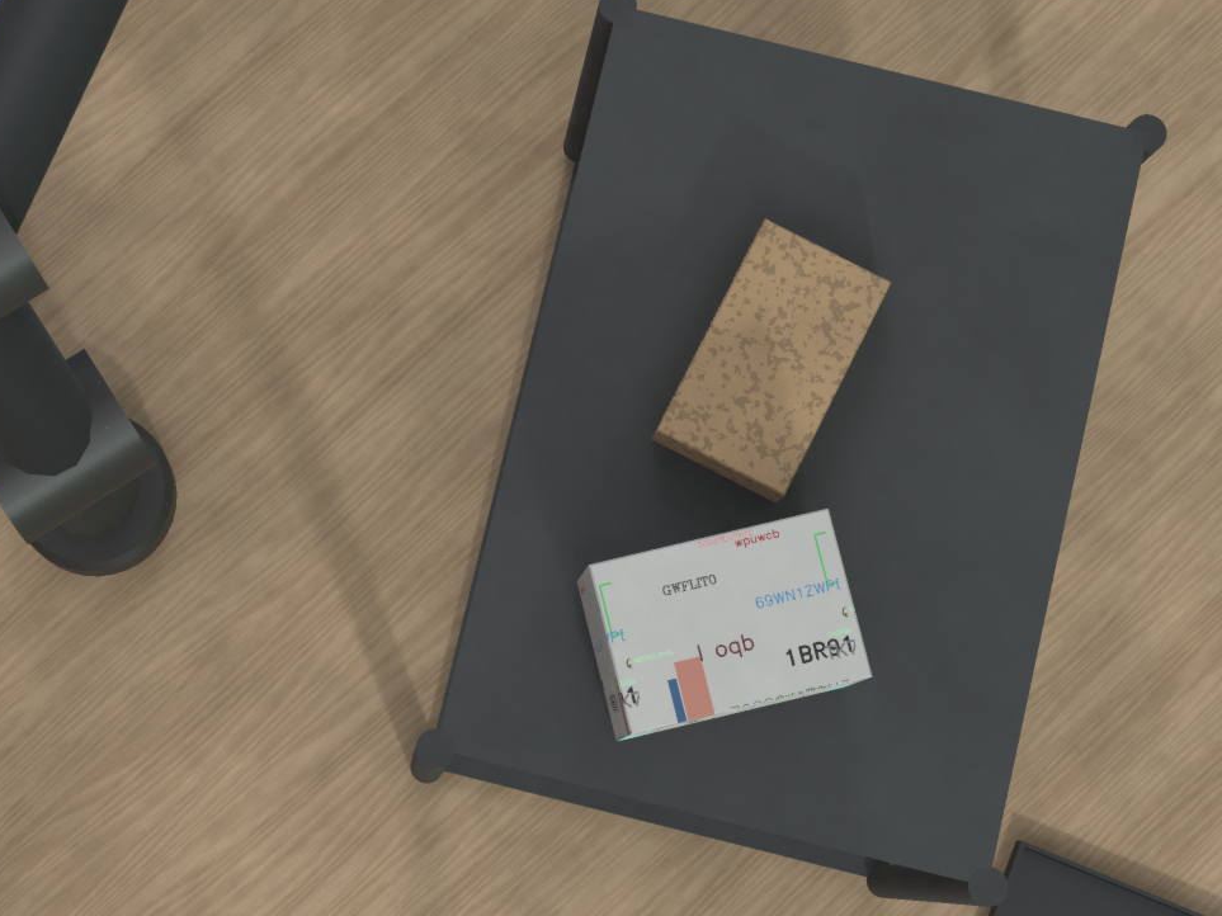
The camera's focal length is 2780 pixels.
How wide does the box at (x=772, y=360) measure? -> 60 millimeters
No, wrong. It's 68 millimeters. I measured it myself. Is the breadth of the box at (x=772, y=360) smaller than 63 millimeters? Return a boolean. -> False
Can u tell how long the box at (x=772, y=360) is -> 122 millimeters
